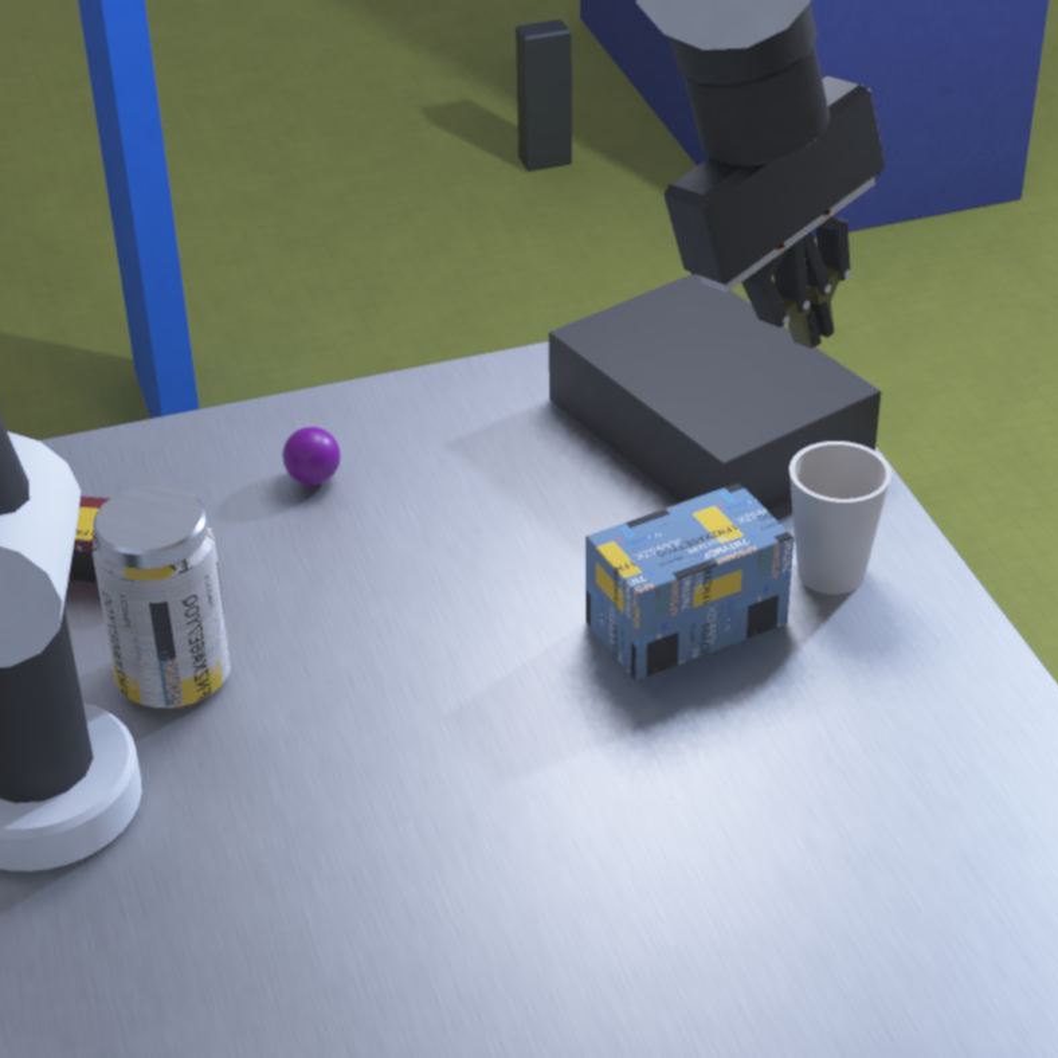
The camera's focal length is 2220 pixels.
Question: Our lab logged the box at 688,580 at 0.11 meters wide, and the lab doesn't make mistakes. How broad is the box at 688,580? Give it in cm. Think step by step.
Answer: Physical span: about 11.0 cm (given)
No estimate is needed, so the answer is 11.0 cm.
